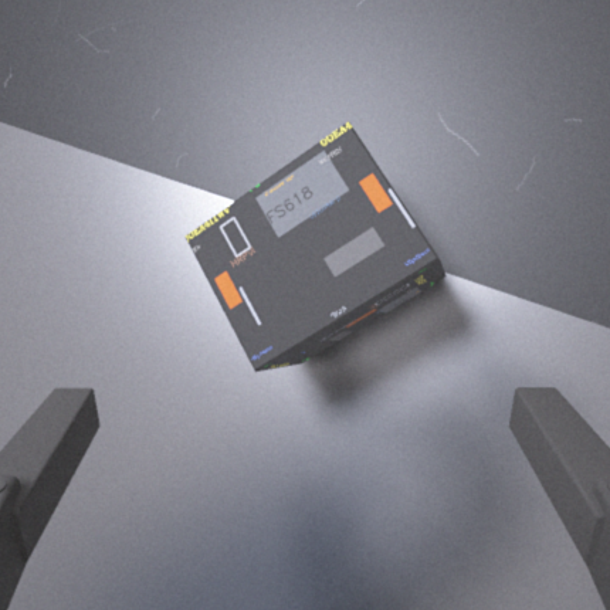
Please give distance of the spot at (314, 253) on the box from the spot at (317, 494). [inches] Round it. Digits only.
4
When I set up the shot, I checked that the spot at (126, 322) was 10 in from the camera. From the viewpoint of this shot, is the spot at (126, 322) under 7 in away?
no
